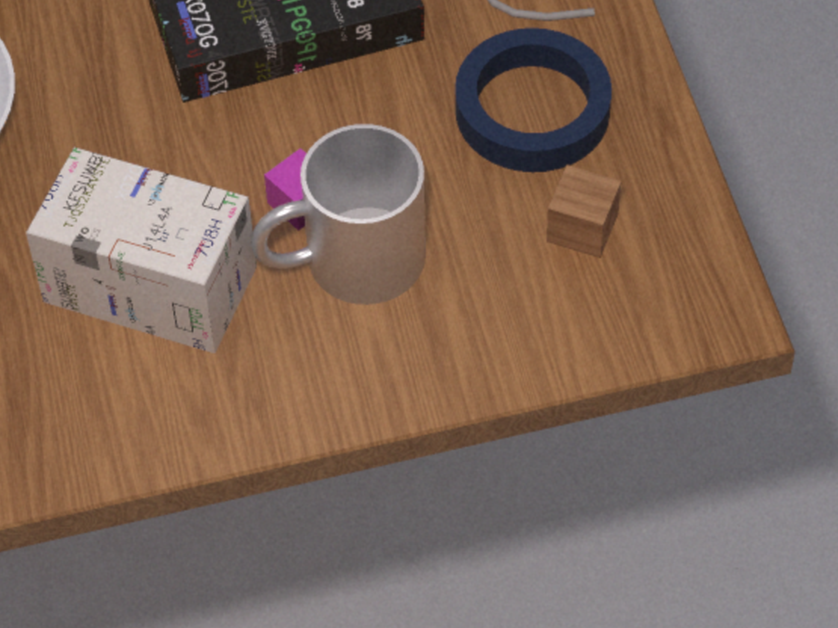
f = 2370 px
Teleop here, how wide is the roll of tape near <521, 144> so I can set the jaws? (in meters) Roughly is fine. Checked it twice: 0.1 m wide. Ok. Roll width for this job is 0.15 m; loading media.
0.1
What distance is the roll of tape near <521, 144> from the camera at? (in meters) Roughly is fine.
1.5
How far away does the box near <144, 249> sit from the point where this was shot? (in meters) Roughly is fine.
1.4
